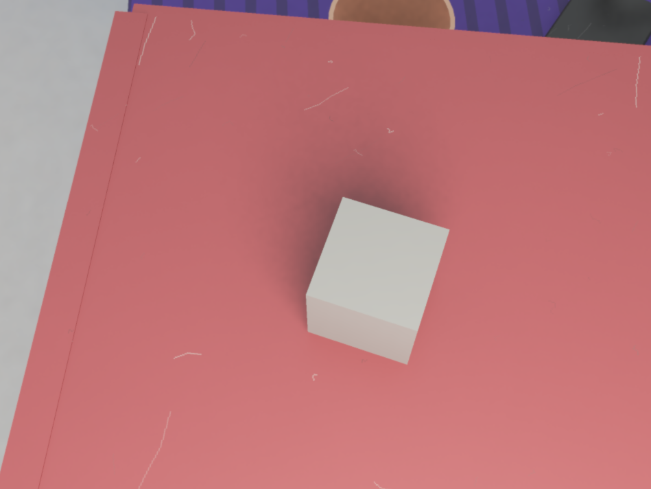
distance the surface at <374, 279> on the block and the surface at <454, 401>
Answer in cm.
3.8 cm
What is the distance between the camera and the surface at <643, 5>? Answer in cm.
70.9 cm
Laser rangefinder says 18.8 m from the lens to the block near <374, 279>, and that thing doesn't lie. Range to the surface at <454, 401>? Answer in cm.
20.3 cm
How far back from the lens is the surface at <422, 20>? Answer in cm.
61.6 cm
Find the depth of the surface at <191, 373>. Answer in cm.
20.5 cm
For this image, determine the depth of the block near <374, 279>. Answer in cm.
About 18.8 cm, going by the photo. Is 18.8 m a typo?
